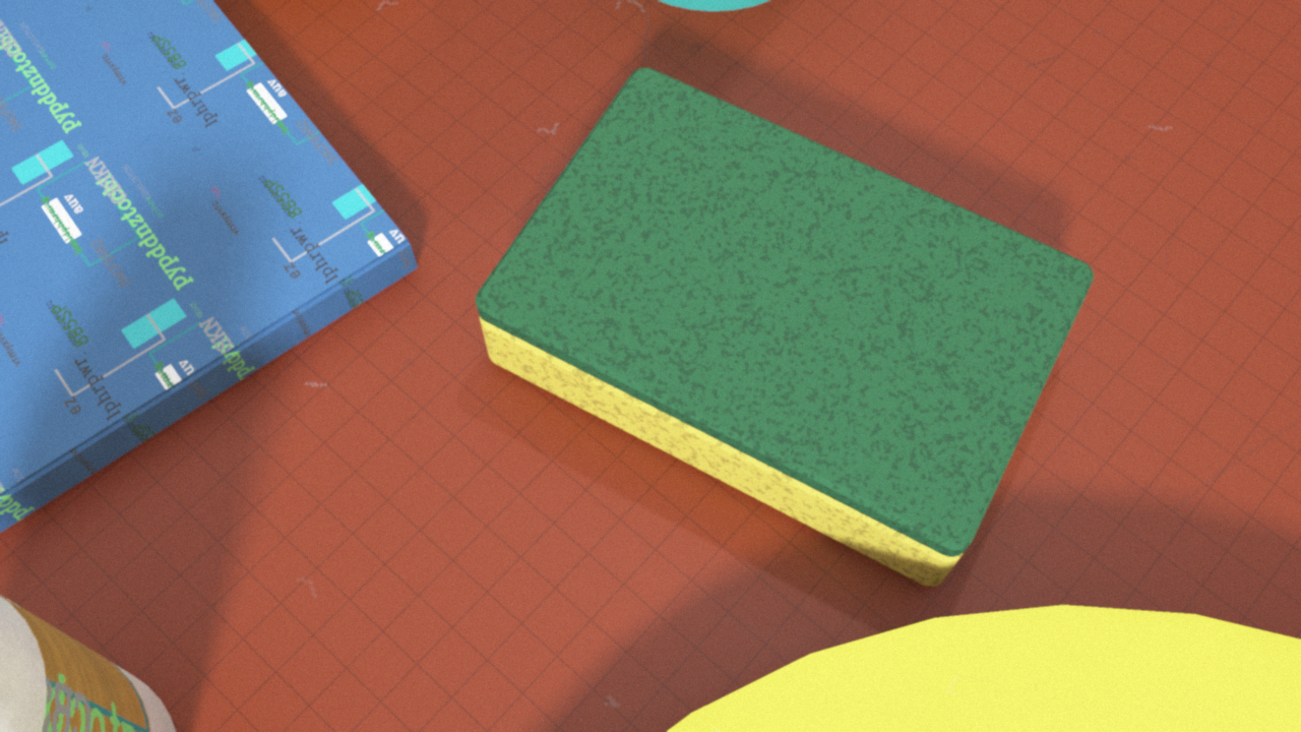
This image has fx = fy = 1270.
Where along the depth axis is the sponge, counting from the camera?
24.4 centimetres

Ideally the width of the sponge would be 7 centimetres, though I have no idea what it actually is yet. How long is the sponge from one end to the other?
10.3 centimetres

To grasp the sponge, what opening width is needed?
7.1 centimetres

